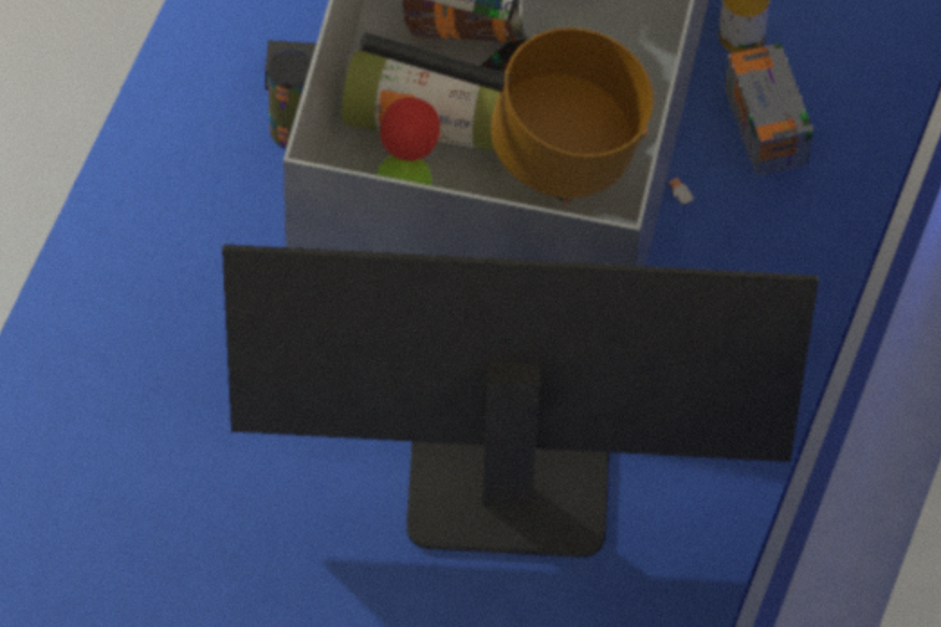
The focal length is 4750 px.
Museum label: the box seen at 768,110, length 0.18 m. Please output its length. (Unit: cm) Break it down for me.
True span: about 18.0 cm (as stated)
There's nothing to calculate: the length is 18.0 cm.
